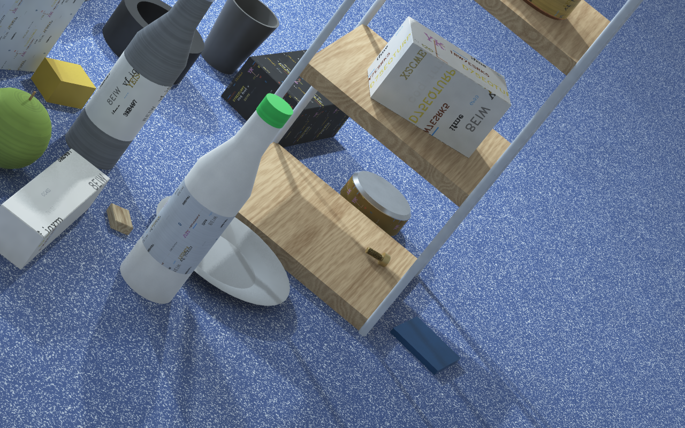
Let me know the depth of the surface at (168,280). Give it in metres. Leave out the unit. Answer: 1.96
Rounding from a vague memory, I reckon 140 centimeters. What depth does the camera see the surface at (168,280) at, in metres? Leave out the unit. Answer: 1.96
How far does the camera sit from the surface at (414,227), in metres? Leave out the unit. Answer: 2.5
